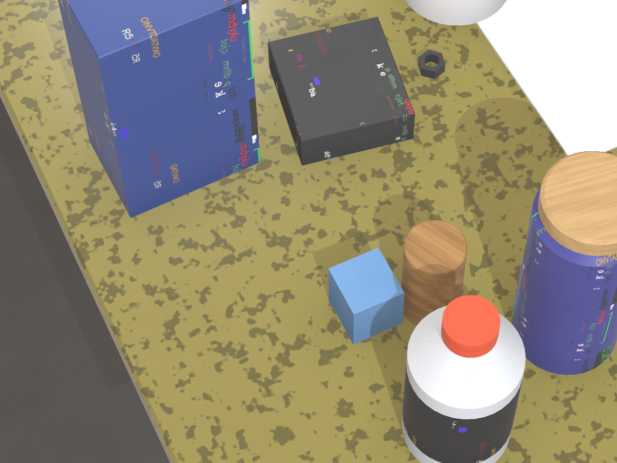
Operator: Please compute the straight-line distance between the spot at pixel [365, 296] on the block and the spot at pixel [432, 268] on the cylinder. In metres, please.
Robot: 0.048 m.
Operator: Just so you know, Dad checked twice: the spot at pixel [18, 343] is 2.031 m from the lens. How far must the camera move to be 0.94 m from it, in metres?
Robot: 1.091 m.
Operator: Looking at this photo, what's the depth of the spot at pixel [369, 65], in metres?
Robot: 1.068 m.
